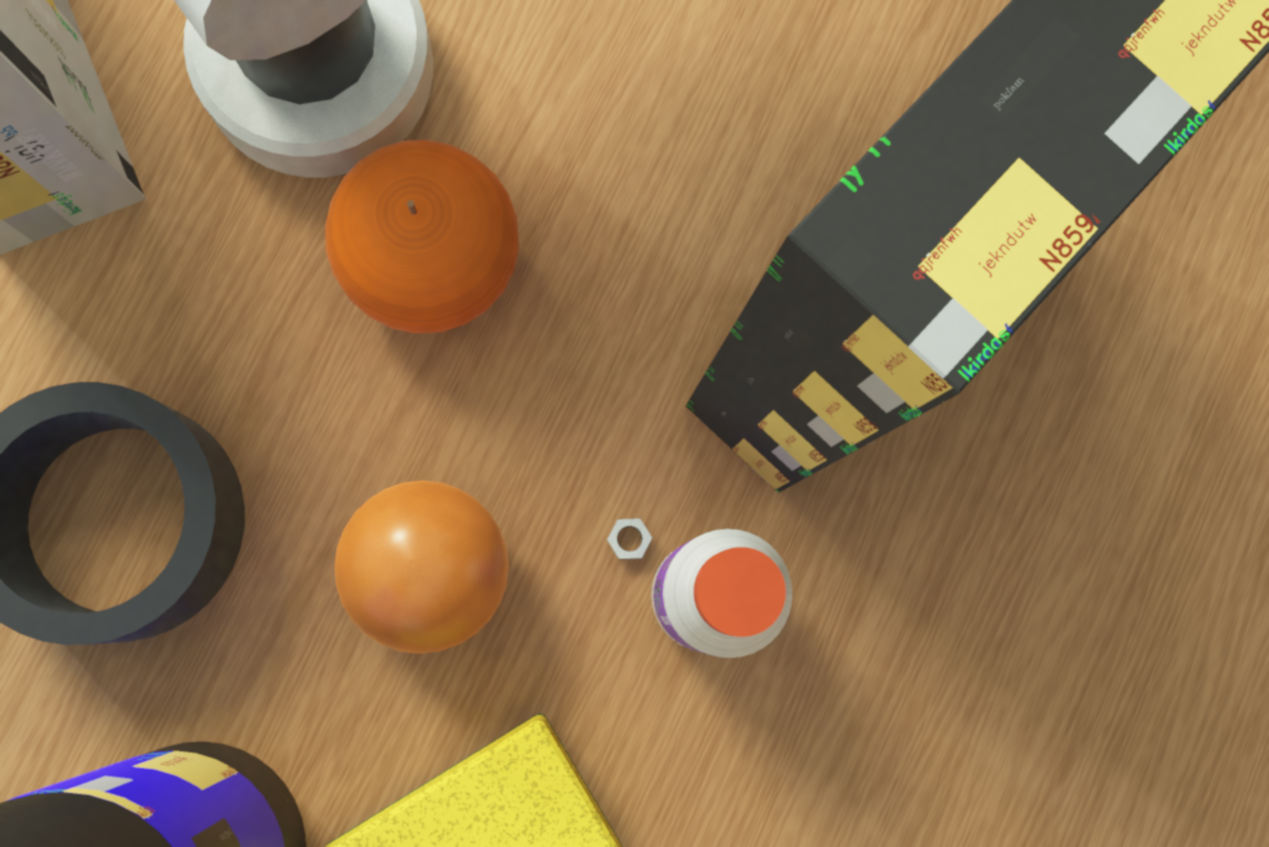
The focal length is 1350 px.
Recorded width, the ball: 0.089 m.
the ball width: 0.089 m
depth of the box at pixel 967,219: 0.438 m
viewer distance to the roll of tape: 0.704 m
